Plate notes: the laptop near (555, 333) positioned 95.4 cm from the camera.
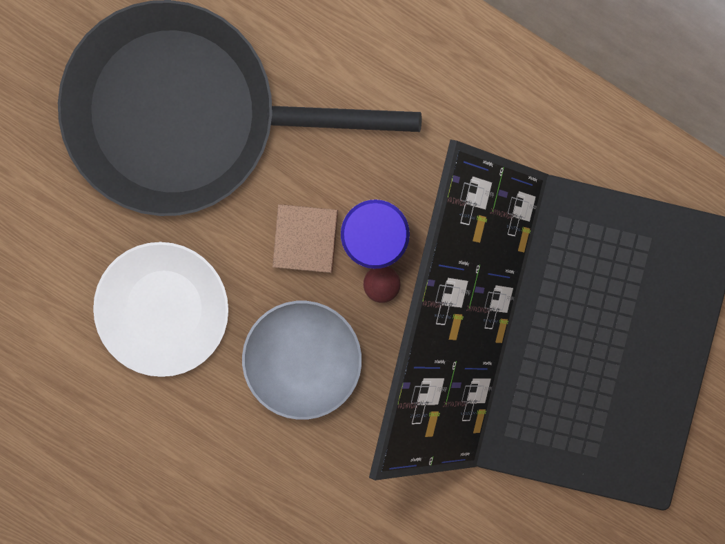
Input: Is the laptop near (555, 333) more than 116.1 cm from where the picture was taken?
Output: no
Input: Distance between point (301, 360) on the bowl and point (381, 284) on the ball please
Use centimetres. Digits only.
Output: 10.1
